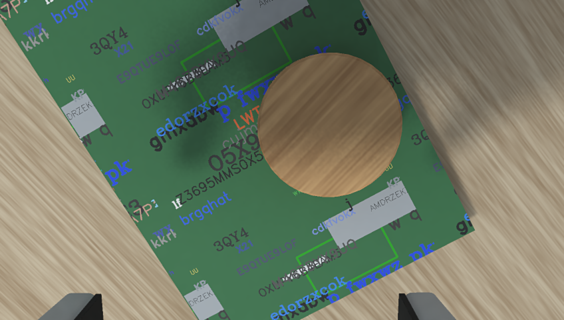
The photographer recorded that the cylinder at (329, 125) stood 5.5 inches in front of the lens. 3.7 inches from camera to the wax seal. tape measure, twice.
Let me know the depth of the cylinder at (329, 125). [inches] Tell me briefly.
The depth at the cylinder at (329, 125) is 5.5 inches.
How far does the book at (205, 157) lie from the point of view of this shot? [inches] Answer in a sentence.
The distance between the lens and the book at (205, 157) is 6.5 inches.
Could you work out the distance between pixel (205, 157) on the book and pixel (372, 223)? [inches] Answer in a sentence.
A string stretched from pixel (205, 157) on the book to pixel (372, 223) would measure 2.6 inches.
